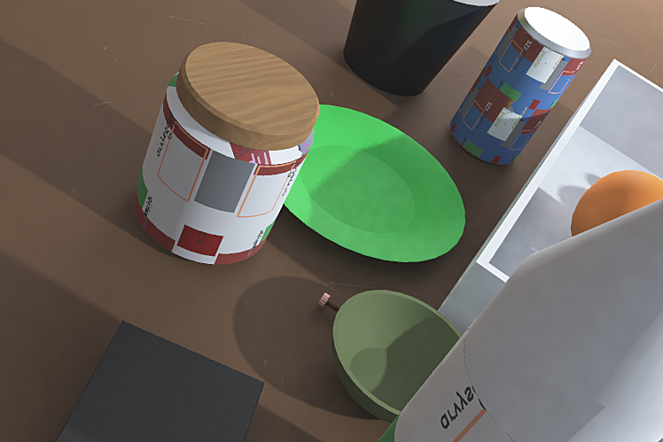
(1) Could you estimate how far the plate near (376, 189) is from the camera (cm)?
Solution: Approximately 61.4 cm.
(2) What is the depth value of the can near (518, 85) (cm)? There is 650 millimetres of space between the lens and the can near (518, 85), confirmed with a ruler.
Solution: 65 cm.
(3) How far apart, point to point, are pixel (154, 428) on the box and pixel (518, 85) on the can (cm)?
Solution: Approximately 41.4 cm.
